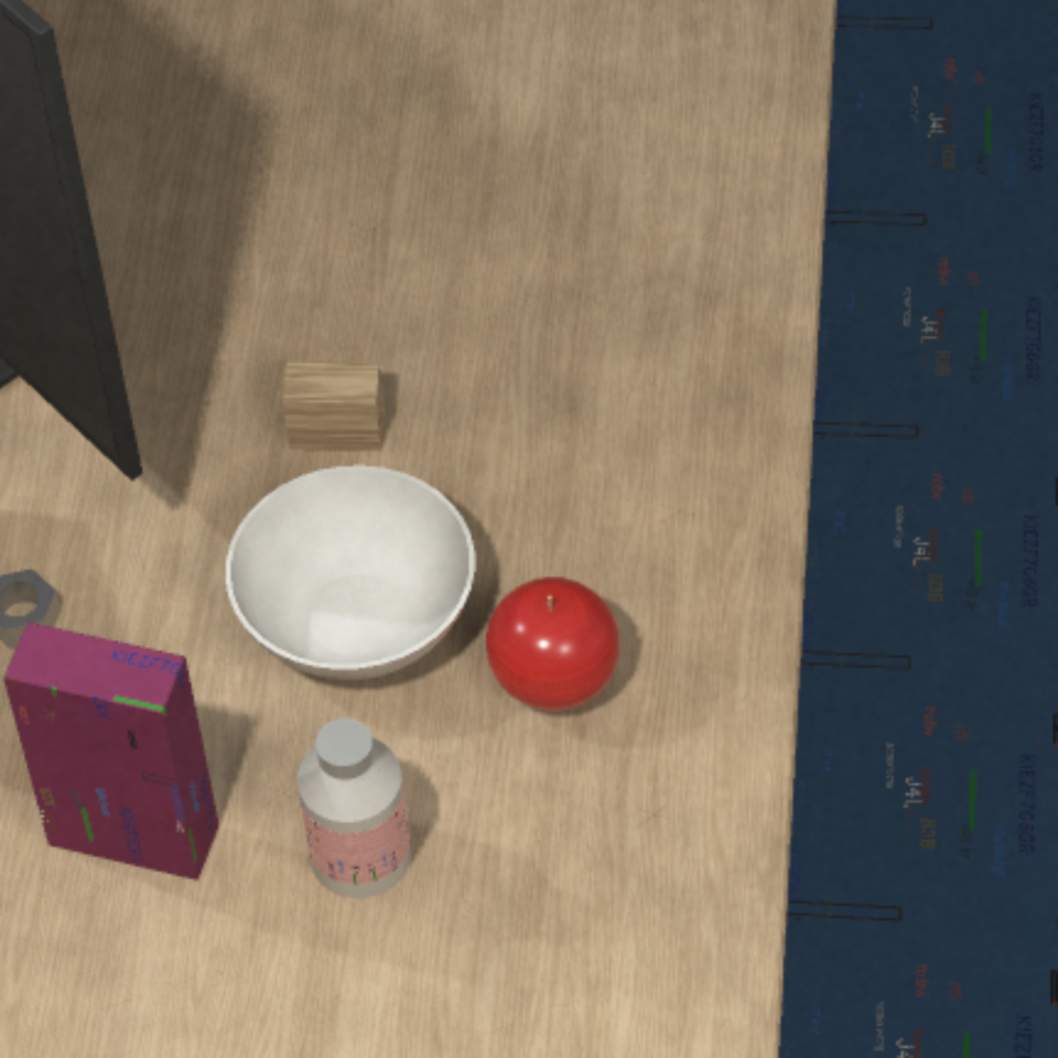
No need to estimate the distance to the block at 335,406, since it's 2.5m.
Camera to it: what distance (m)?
2.5
